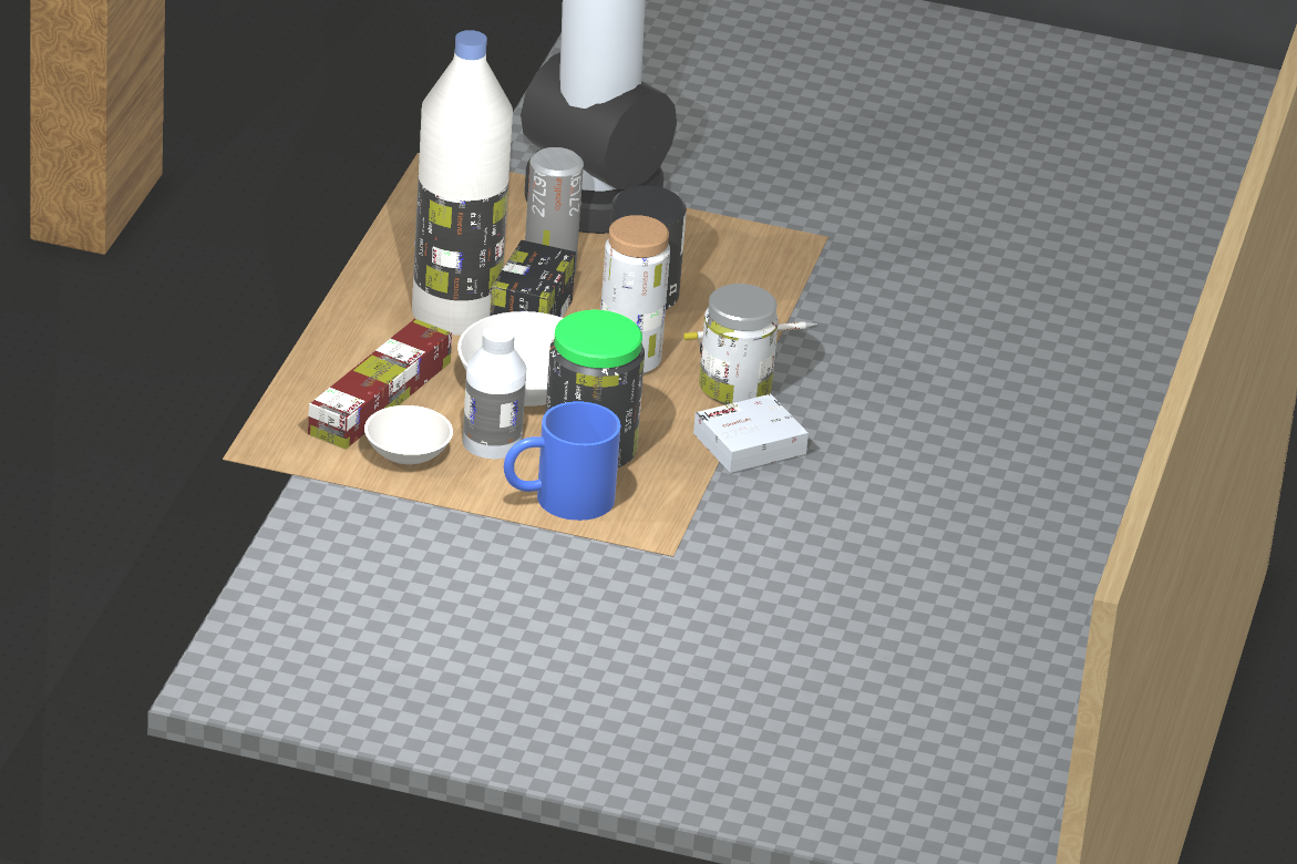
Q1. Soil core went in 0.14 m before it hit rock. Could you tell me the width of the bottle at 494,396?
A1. 0.06 m

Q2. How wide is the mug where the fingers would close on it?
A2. 0.1 m

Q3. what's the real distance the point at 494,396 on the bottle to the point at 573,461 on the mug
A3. 0.12 m

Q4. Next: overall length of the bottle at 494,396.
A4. 0.13 m

